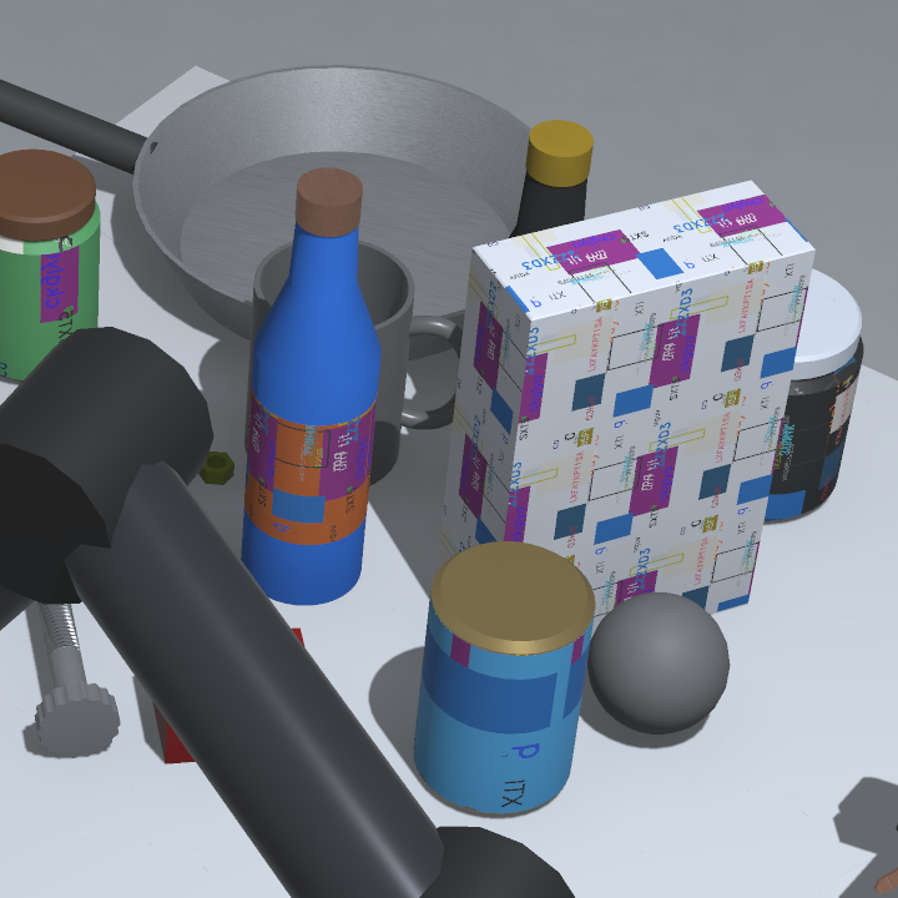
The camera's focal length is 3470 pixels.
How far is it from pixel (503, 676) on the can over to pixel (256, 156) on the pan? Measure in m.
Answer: 0.52 m
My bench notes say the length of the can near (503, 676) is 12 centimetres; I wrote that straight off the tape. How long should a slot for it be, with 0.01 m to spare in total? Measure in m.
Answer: 0.13 m
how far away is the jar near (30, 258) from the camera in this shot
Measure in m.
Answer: 1.67 m
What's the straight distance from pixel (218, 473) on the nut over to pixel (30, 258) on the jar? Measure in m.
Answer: 0.14 m
